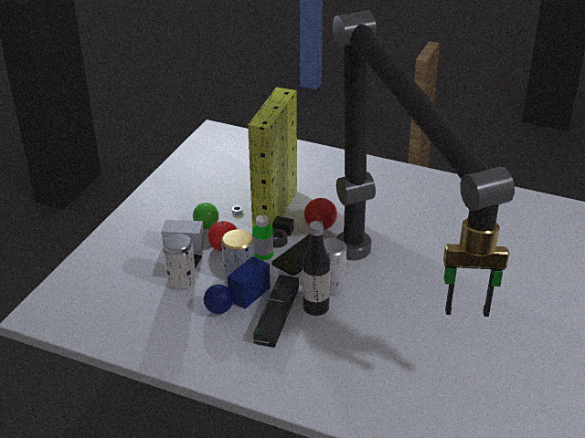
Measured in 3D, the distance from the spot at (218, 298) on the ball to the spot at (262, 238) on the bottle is 0.2 m.
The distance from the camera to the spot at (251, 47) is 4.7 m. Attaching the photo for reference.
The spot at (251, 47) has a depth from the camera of 4.7 m.
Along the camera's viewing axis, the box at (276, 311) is 1.9 m out.
